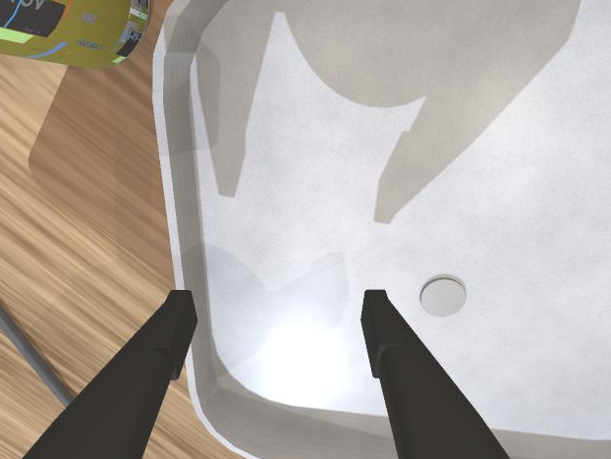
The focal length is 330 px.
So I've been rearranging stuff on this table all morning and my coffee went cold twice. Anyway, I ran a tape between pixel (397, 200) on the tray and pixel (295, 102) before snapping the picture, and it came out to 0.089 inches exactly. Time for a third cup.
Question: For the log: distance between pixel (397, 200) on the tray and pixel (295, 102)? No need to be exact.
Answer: About 2 inches, going by the photo. Is 0.089 inches a typo?

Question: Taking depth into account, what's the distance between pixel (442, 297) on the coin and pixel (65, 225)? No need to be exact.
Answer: 7 inches

